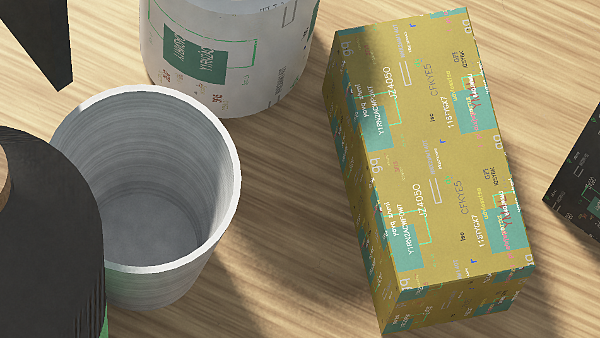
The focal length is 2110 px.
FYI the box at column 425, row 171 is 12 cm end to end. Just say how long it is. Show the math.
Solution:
Actual span = 12.0 cm, as given
There's nothing to calculate: the length is 12.0 cm.
